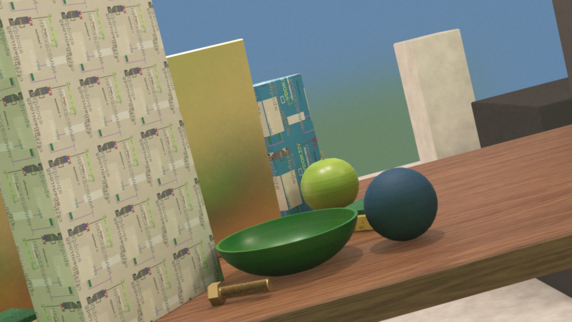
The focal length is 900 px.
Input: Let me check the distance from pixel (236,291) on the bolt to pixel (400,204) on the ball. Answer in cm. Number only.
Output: 17.1
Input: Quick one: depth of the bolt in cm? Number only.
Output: 79.8
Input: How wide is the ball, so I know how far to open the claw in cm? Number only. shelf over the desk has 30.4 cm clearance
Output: 6.9
